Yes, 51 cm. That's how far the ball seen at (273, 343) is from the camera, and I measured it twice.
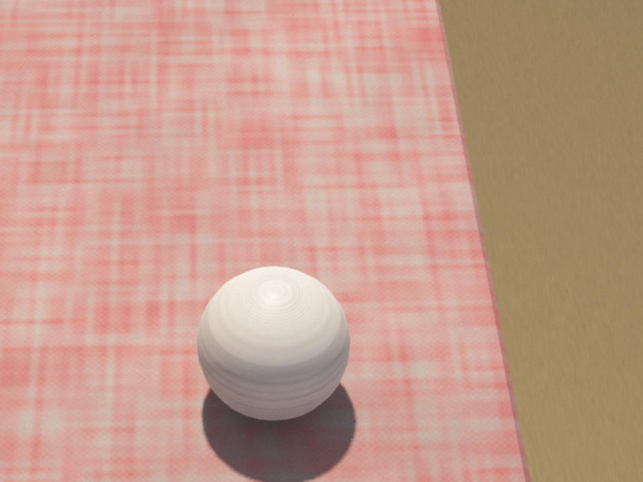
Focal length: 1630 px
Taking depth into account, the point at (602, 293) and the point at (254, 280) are 113 cm apart.
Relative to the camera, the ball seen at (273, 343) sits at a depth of 51 cm.
